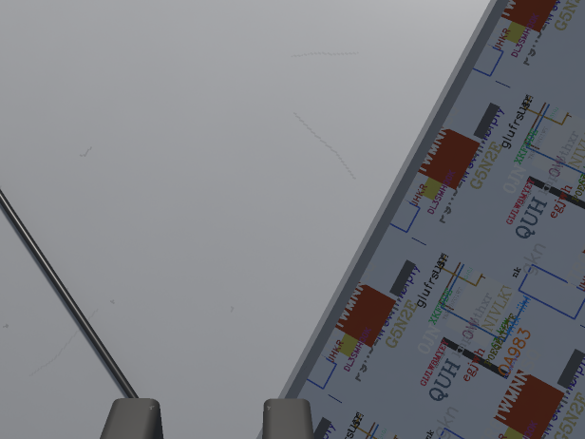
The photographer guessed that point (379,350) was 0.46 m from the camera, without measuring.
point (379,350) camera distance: 0.979 m
